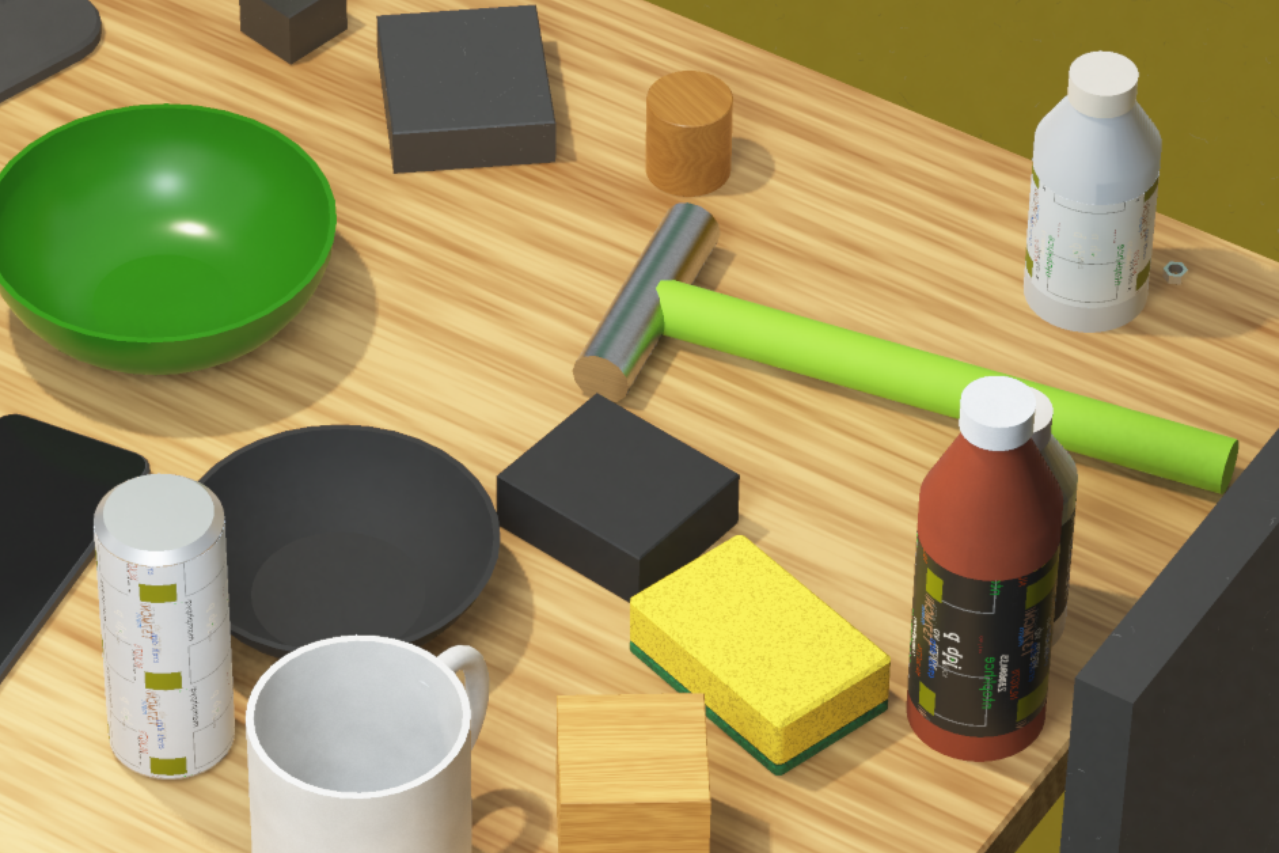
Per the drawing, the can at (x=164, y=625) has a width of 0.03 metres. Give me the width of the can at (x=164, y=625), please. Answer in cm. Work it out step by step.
Physical size = 3.0 cm (as stated)
There's nothing to calculate: the width is 3.0 cm.
